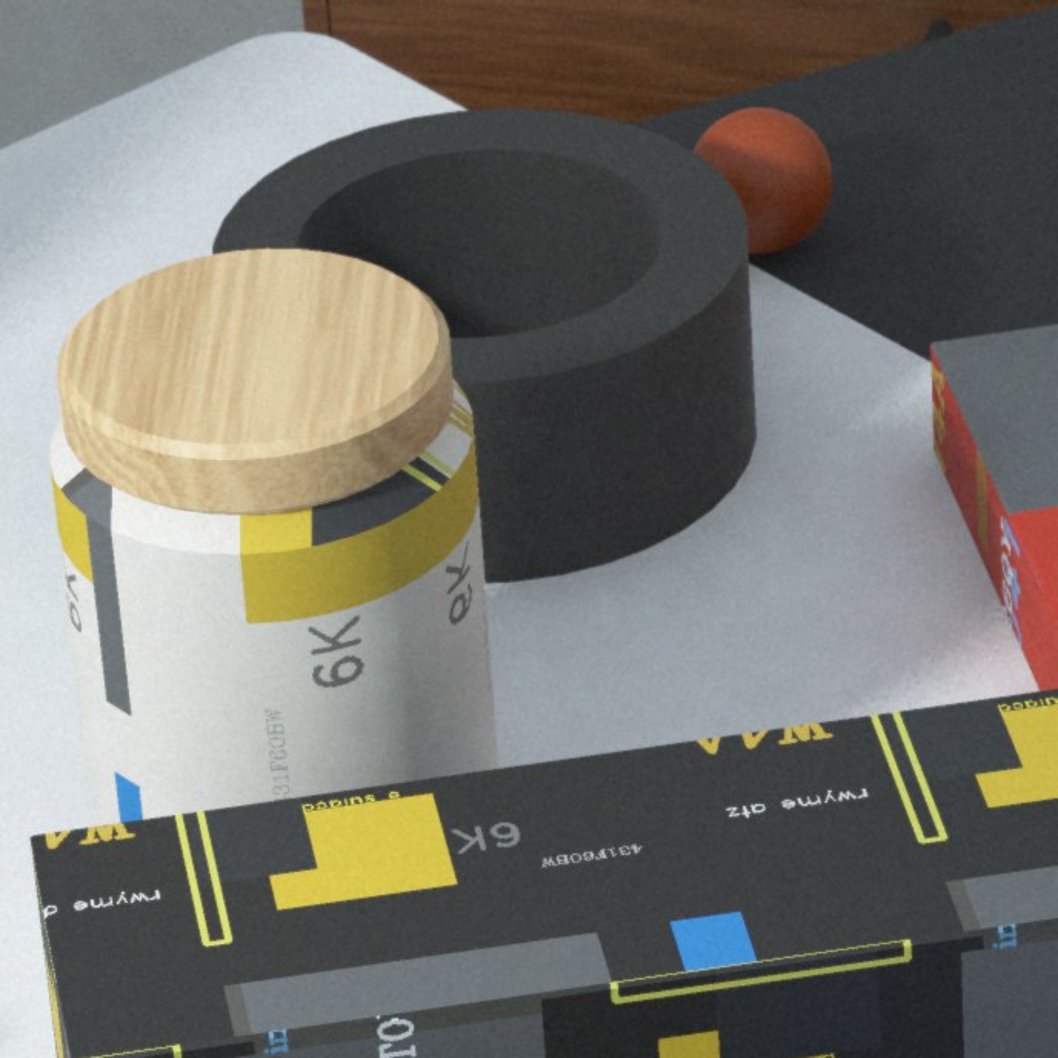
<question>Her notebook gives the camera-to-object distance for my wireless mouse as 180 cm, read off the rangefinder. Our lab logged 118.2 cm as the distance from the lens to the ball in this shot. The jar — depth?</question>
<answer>98.2 cm.</answer>
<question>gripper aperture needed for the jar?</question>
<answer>6.3 cm wide.</answer>
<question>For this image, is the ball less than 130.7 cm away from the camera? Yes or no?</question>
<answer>Yes</answer>
